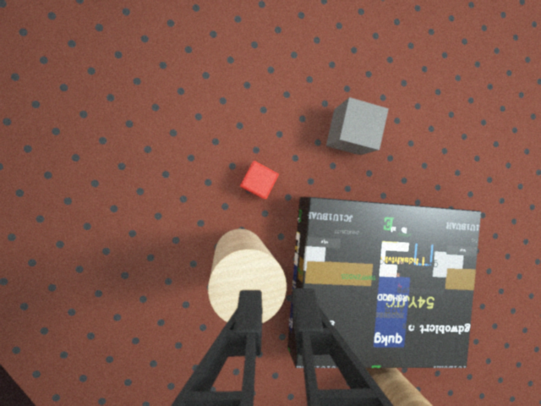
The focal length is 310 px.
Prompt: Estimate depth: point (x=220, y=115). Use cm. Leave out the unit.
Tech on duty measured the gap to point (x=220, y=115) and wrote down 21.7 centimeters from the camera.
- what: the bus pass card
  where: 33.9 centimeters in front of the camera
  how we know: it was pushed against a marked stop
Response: 21.7

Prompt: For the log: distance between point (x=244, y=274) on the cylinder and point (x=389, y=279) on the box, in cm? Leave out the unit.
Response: 11.7

